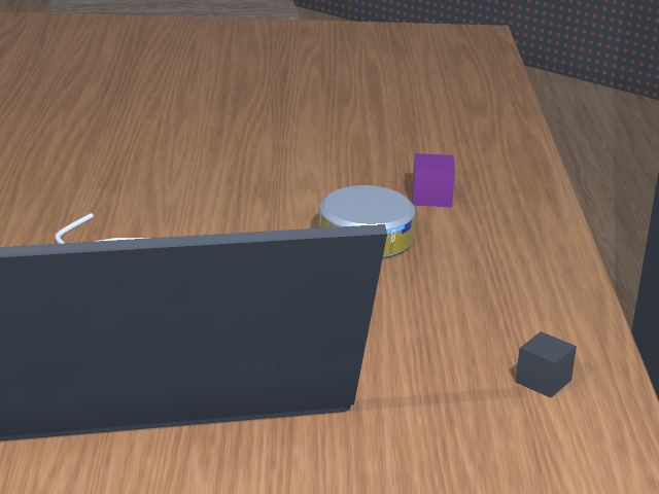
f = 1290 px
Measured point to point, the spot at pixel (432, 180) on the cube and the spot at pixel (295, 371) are 38.3 cm apart.
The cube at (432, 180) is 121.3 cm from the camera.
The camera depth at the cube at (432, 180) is 121.3 cm.
